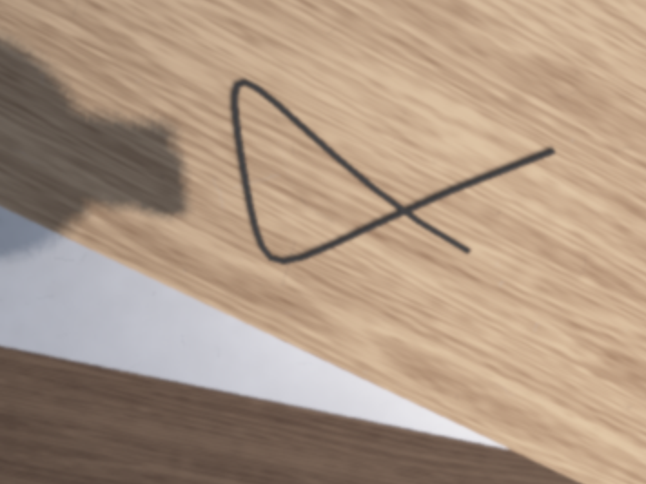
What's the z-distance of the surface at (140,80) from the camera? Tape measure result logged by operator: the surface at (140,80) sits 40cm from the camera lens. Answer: It's 40cm away.
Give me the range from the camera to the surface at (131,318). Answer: Depth: 44.8cm.
